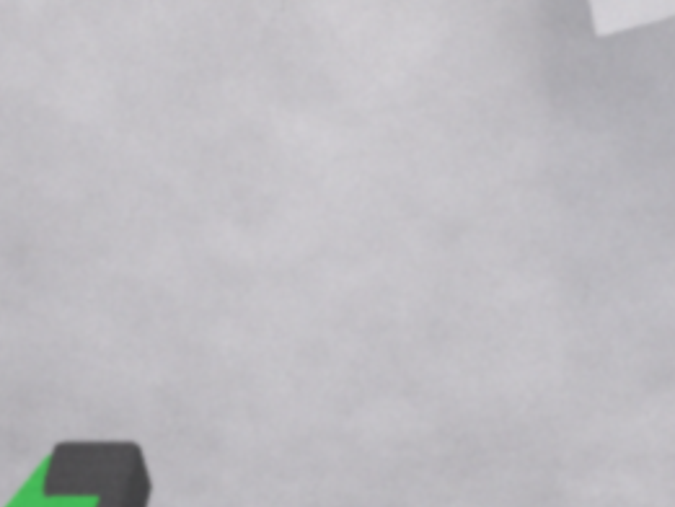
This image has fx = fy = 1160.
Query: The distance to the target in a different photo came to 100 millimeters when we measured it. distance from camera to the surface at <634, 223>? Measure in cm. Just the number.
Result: 44.1
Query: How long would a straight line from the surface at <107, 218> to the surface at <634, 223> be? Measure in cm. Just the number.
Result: 20.3
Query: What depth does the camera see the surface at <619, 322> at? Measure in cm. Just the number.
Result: 47.3
